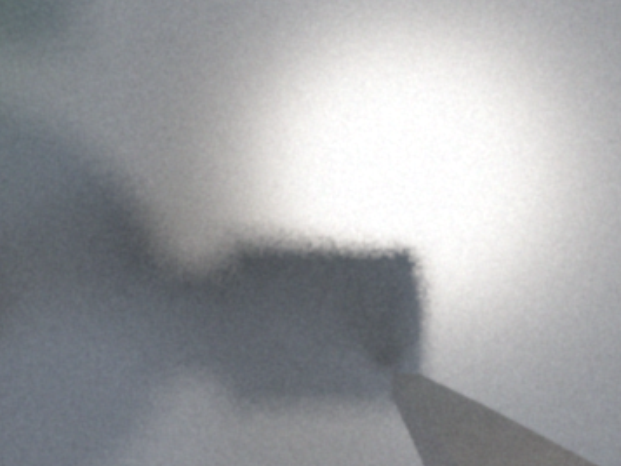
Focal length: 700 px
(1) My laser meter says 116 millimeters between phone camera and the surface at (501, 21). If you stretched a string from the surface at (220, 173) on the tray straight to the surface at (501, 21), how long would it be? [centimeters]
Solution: Roughly 5.2 centimeters
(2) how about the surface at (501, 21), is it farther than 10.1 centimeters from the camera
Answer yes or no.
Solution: Yes
